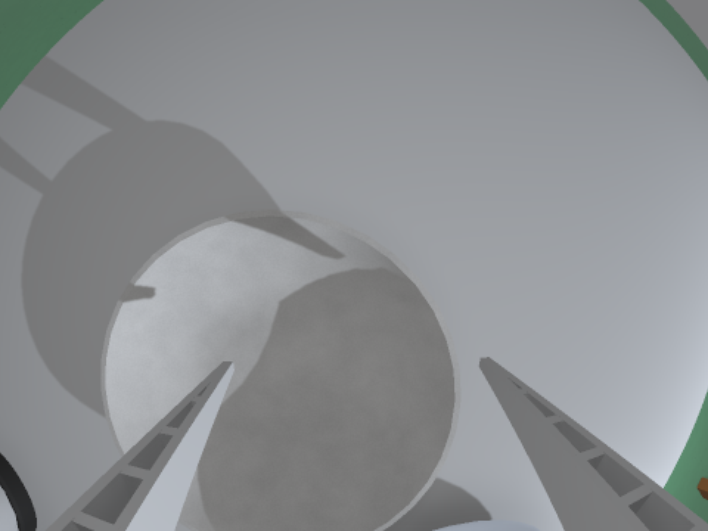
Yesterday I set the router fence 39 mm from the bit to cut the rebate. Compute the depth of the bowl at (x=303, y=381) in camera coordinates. ~164 mm
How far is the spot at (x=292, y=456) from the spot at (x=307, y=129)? ~186 mm
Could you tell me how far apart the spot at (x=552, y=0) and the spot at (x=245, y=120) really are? ~361 mm
